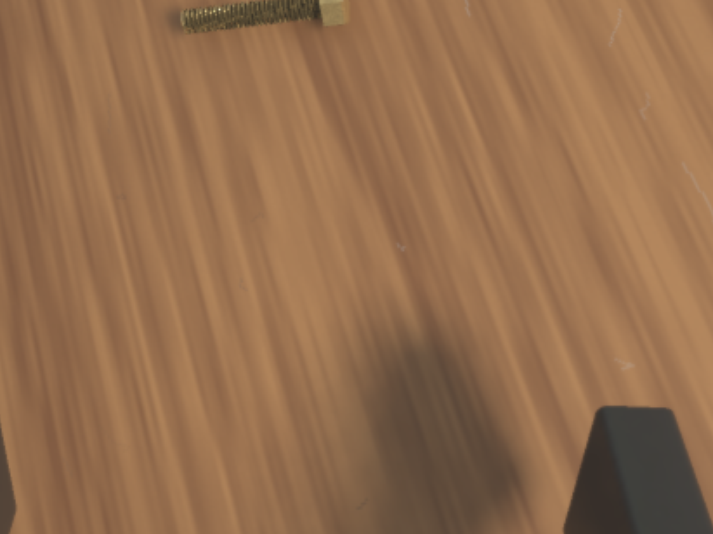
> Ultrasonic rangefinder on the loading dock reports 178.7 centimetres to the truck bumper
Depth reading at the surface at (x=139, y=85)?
The depth is 15.9 centimetres.
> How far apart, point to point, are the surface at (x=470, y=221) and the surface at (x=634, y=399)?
My estimate is 3.1 centimetres.
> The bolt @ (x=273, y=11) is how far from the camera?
The depth is 15.4 centimetres.
